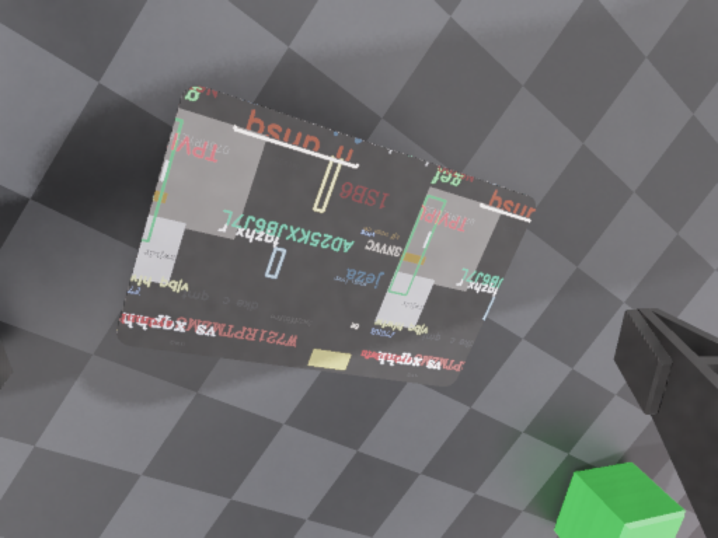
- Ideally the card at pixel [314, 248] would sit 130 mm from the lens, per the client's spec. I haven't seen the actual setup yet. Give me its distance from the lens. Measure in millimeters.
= 133
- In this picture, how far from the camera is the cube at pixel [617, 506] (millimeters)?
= 187
